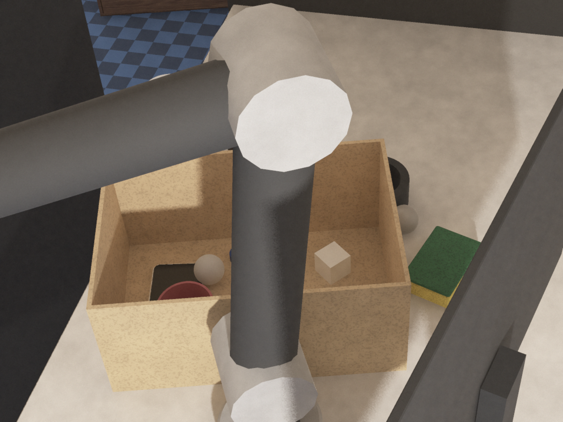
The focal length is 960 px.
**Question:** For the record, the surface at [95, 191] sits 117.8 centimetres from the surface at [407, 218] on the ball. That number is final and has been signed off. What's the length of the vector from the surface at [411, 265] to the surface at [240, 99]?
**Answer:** 73.4 centimetres

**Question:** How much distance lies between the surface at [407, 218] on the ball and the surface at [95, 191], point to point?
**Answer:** 117.8 centimetres

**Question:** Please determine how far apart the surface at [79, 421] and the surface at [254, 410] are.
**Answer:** 34.2 centimetres

